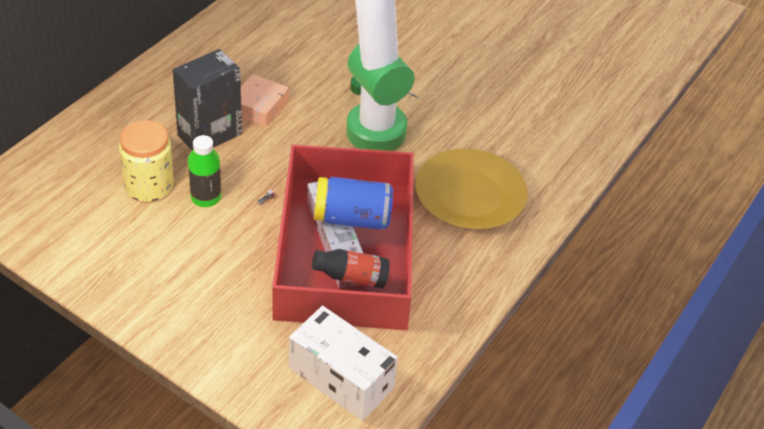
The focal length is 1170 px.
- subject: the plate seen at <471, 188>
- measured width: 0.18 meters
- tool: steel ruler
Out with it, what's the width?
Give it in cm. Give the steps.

Physical span ~ 18.0 cm, as given
Answer: 18.0 cm
